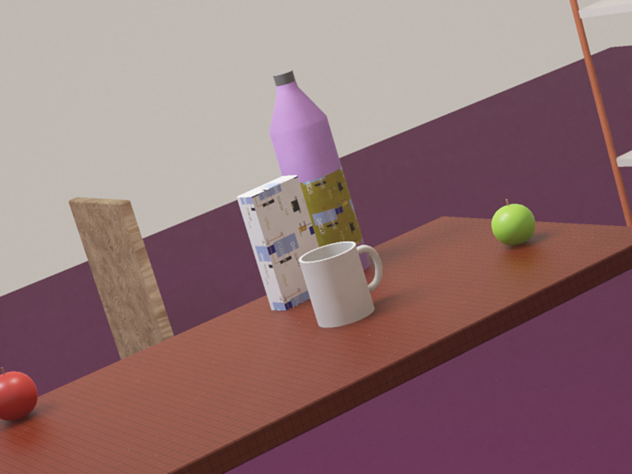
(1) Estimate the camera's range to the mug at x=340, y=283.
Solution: ~2.13 m
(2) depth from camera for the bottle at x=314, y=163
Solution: ~2.34 m
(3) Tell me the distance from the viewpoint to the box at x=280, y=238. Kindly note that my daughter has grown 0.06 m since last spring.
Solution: ~2.29 m
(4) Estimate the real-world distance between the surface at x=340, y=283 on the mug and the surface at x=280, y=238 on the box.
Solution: ~0.19 m
